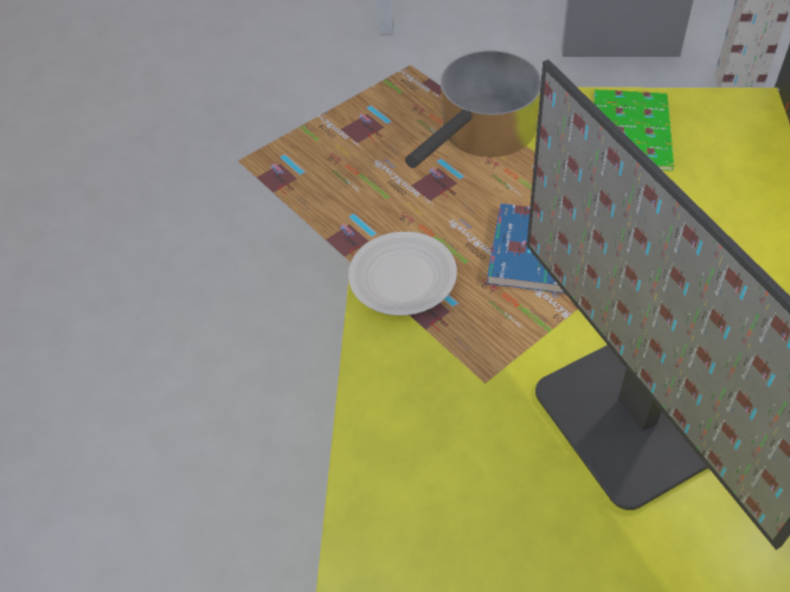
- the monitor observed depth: 37 inches
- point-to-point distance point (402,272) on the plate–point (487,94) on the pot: 17 inches
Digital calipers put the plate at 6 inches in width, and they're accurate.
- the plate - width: 6 inches
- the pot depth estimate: 58 inches
